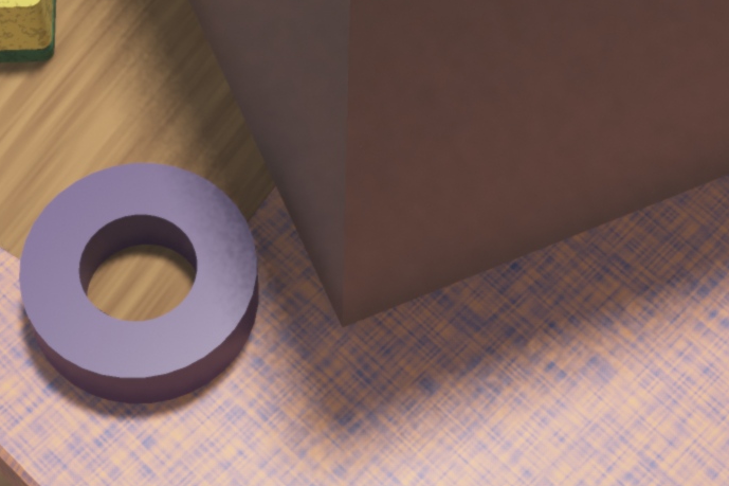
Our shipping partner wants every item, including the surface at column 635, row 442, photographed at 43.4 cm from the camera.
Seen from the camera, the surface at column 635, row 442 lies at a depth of 49.4 cm.
